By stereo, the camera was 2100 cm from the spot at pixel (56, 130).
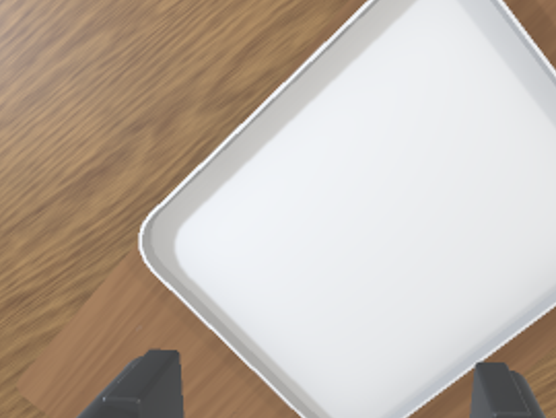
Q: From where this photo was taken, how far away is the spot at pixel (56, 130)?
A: That 2100 cm doesn't fit this picture. I'd estimate 42.1 cm.
